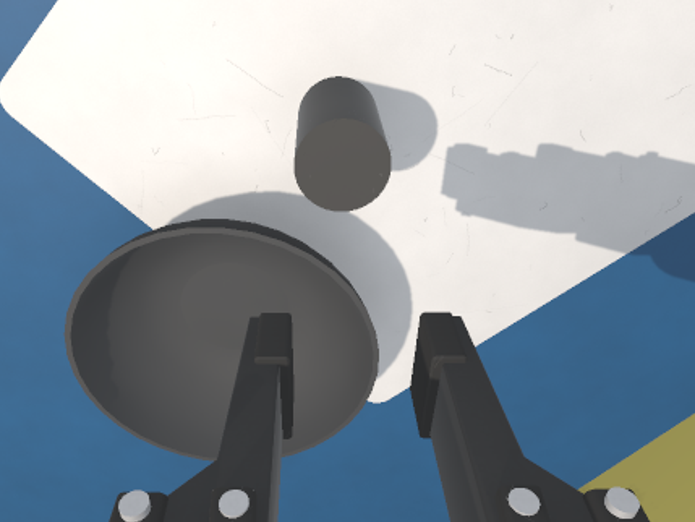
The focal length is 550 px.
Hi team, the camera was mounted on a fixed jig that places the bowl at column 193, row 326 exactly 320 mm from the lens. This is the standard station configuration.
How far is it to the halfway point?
160 mm
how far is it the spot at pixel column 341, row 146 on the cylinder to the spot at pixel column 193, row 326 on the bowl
165 mm
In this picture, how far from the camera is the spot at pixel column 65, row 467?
391 mm
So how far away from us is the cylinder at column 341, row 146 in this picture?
208 mm
